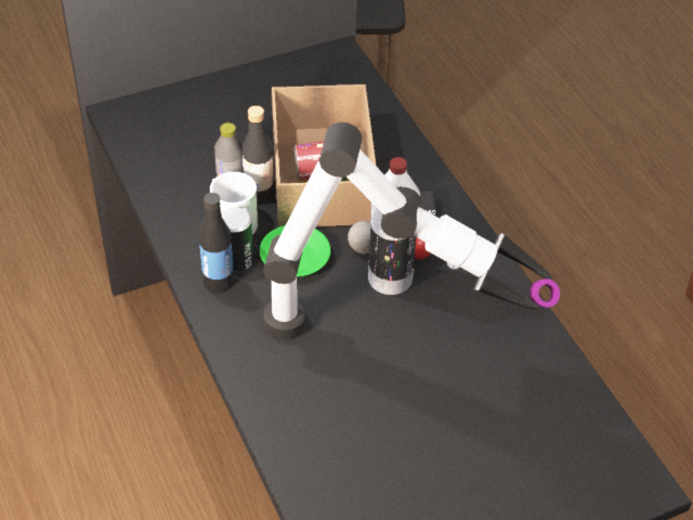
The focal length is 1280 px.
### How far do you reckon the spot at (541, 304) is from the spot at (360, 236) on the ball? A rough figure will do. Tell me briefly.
0.4 m or so.

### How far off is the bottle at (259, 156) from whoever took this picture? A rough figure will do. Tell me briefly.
2.6 m or so.

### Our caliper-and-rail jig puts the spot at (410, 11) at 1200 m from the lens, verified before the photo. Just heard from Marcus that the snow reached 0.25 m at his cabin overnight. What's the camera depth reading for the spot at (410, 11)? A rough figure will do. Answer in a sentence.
1200 m can't be right. It looks like about 4.2 m.

